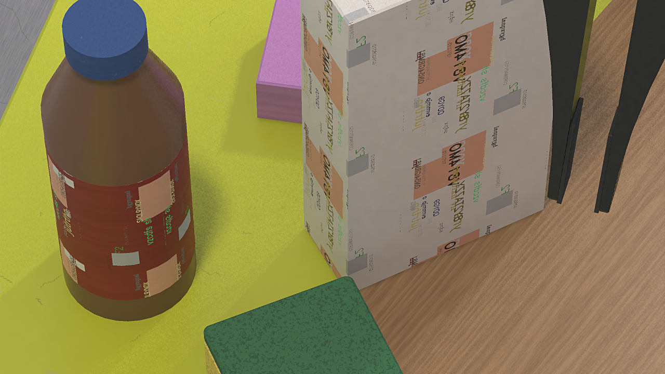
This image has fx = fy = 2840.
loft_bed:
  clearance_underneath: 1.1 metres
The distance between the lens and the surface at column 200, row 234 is 1.14 metres.
